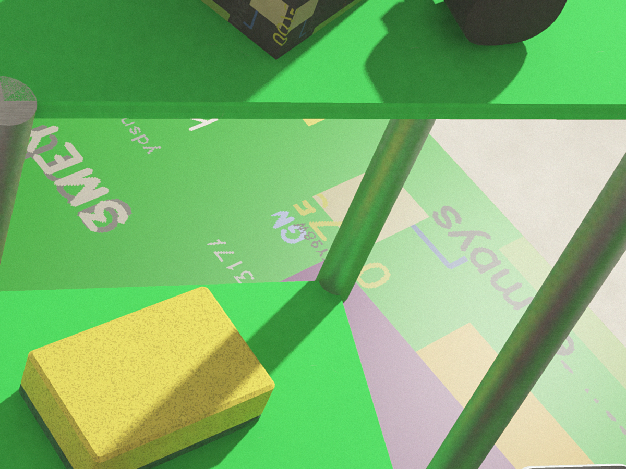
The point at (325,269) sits 93.6 cm from the camera.
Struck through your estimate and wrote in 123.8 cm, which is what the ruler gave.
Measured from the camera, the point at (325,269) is 123.8 cm away.
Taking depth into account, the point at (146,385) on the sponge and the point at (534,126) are 201.1 cm apart.
